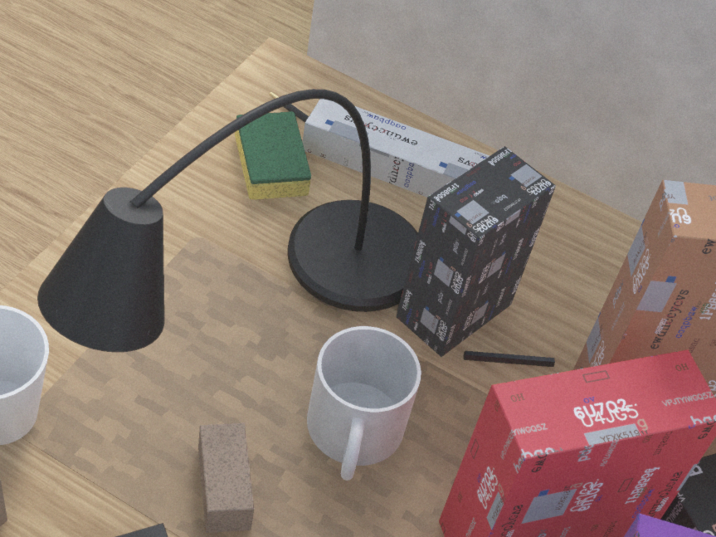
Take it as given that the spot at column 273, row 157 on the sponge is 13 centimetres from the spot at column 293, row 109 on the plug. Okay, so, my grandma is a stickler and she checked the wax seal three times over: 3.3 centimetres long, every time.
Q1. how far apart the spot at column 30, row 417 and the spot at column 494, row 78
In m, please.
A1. It comes to 0.885 m.

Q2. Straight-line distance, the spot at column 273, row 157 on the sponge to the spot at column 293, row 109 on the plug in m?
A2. It comes to 0.13 m.

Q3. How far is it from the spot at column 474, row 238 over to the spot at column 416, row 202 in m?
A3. 0.323 m

